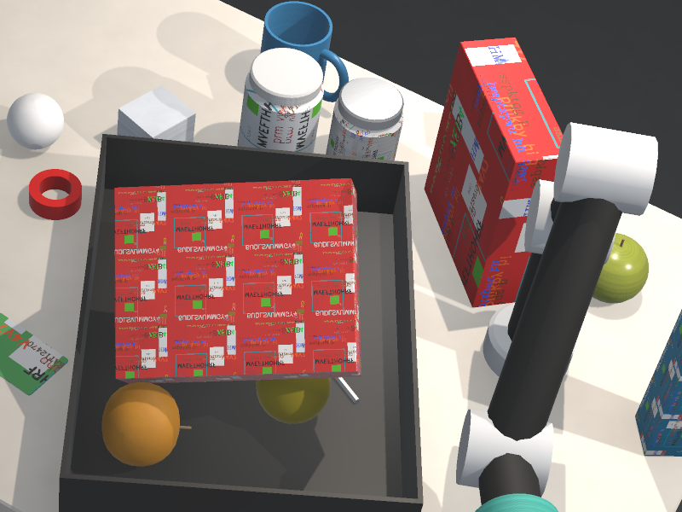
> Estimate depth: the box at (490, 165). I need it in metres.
It's roughly 1.59 metres from the lens.
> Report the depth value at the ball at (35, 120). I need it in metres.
Around 1.7 metres.
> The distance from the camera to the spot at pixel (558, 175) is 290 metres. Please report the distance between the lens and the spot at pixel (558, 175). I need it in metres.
290 metres can't be right. It looks like about 1.39 metres.
